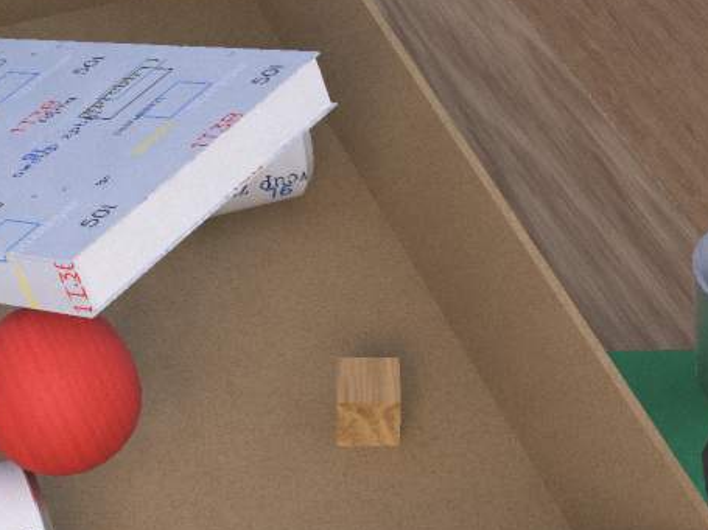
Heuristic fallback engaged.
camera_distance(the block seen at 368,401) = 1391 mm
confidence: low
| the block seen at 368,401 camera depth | 1004 mm |
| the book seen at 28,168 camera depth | 932 mm |
